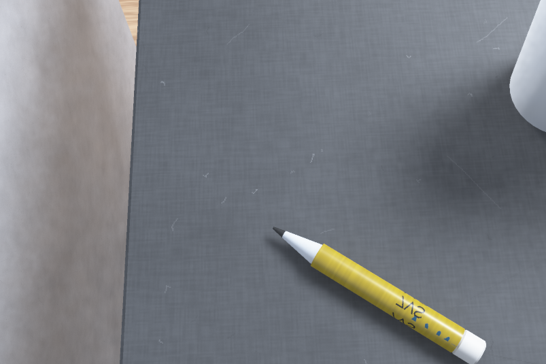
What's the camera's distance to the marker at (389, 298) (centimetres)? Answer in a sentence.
The distance between the lens and the marker at (389, 298) is 31.4 cm.

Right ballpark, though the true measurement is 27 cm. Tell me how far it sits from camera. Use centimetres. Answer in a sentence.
The range from the camera to the marker at (389, 298) is 27 cm.

